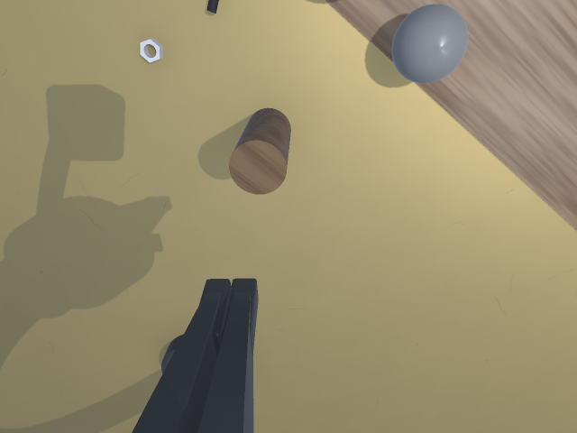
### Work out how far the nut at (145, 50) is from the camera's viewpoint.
Seen from the camera, the nut at (145, 50) lies at a depth of 236 millimeters.

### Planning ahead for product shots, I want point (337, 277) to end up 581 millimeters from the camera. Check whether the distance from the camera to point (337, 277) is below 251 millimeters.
nope

